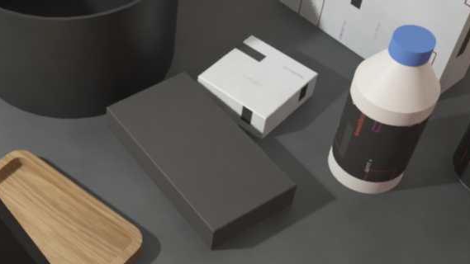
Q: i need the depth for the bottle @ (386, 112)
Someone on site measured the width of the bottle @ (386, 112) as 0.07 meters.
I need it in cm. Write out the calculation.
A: Physical size = 7.0 cm (from the question)
Endpoints: (349, 91), (424, 125)
Size in the image = √((424 - 349)² + (125 - 91)²) = 82 px
Focal length ≈ 720 px
Depth = focal length × physical size / size in the image = 720 × 7.0 / 82 = 61.5 cm
